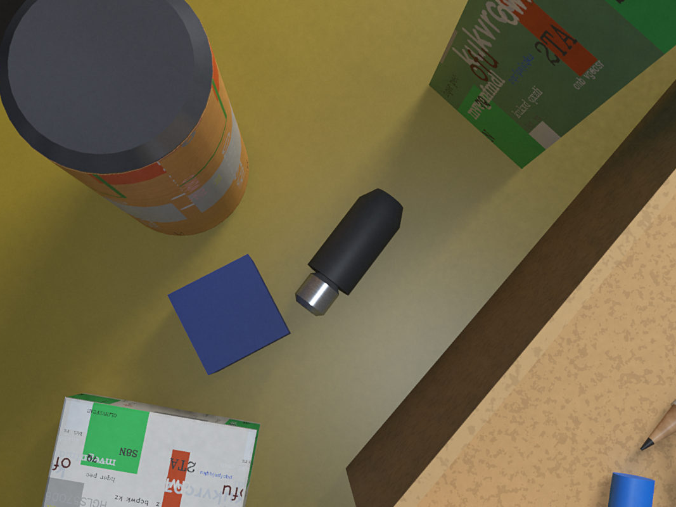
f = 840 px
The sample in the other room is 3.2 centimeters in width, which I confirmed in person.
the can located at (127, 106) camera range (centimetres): 20.7
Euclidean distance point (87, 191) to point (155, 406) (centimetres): 9
